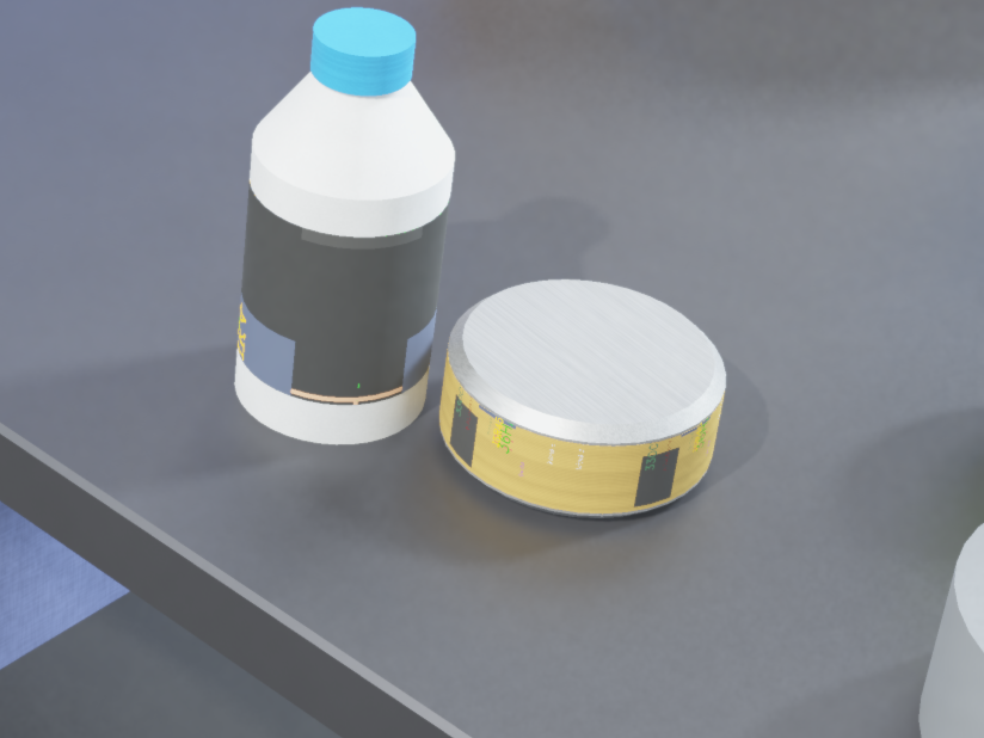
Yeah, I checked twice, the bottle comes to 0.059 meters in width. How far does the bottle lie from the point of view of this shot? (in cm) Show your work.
Real size = 5.9 cm (your figure)
Endpoints: (247, 214), (444, 237)
Size in pixels = √((444 - 247)² + (237 - 214)²) = 198 px
Focal length ≈ 2720 px
Depth = focal length × real size / size in pixels = 2720 × 5.9 / 198 = 81.1 cm
